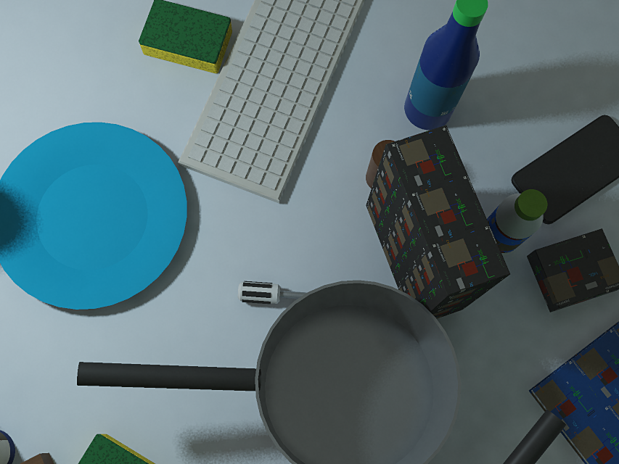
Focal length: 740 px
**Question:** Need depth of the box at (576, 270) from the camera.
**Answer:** It's 33.2 inches away.

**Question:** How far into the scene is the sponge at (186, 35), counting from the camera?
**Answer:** Approximately 35.8 inches.

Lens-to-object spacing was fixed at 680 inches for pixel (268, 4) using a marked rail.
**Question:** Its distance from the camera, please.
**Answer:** It looks closer to 37.2 inches, so I'd double-check that 680 inches.

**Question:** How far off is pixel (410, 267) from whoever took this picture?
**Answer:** The camera is 30.3 inches from pixel (410, 267).

